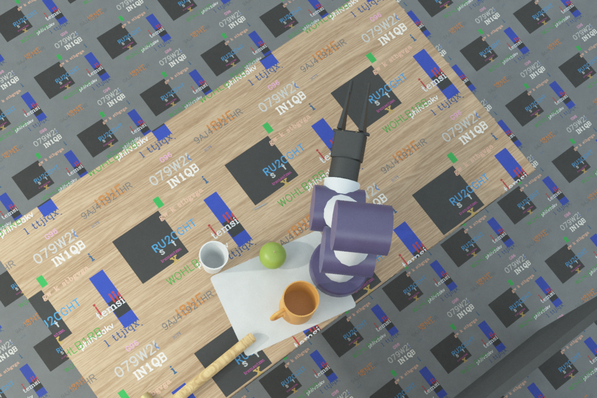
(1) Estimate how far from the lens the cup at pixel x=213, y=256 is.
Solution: Approx. 9 ft
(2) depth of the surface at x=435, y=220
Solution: Approx. 9.3 ft
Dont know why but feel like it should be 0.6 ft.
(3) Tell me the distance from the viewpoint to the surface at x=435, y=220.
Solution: Approx. 9.3 ft
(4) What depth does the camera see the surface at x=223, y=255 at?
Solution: Approx. 8.9 ft
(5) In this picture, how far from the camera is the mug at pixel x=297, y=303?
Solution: Approx. 9 ft
